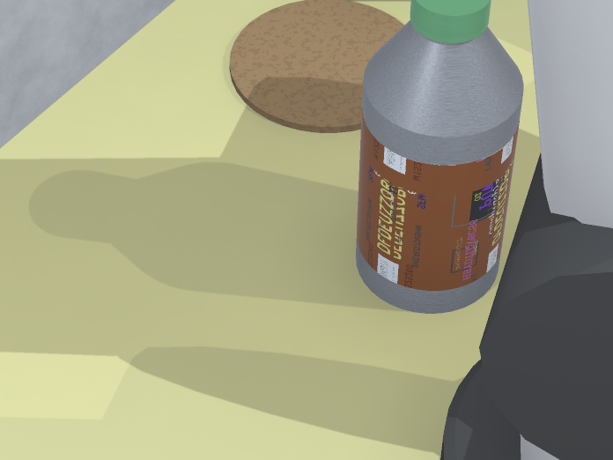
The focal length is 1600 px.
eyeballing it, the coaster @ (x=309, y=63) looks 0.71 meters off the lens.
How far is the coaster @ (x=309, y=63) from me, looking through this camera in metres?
0.791 meters

